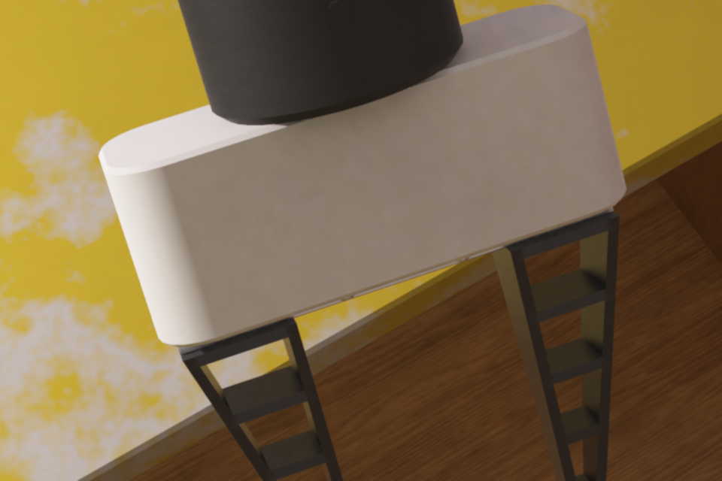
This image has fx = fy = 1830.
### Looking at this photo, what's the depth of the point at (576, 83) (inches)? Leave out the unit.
19.6

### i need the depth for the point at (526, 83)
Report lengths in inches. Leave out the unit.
19.4

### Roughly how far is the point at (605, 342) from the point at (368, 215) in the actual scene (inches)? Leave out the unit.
3.5

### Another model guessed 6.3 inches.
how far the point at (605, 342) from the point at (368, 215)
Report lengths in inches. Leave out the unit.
3.5

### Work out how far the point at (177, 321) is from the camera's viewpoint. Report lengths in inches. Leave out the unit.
19.4

